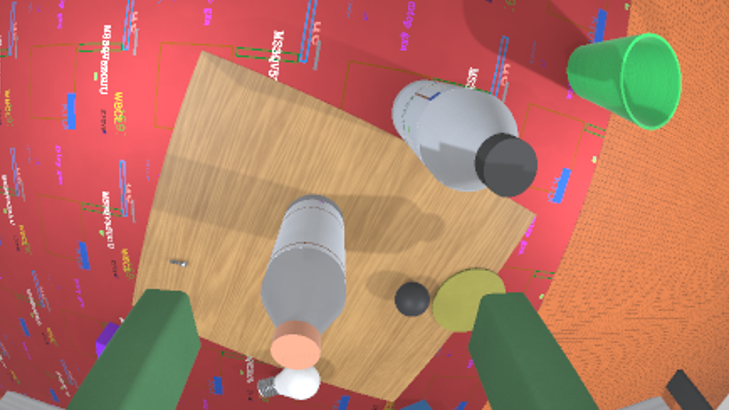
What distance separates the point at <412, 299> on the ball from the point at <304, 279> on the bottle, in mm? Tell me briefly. Roughly 179 millimeters in a straight line.
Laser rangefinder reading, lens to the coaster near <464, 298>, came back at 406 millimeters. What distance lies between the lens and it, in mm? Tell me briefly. That's 406 millimeters.
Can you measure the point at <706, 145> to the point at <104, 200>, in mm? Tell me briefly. Straight line: 2001 millimeters.
